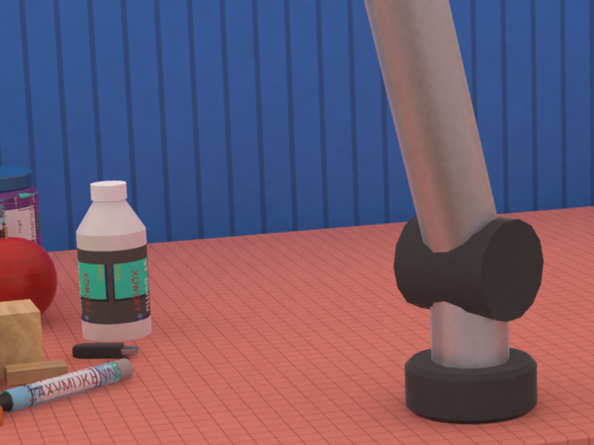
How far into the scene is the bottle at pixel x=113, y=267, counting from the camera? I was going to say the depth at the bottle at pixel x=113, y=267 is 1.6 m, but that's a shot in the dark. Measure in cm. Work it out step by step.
Physical span ~ 5.8 cm
Edge pixels: (78, 263), (147, 259)
Apparent span = sqrt((147 - 78)**2 + (263 - 259)**2) = 69 px
Focal length ~ 1720 px
Depth = focal length * physical span / apparent span = 1720 * 5.8 / 69 = 144.6 cm
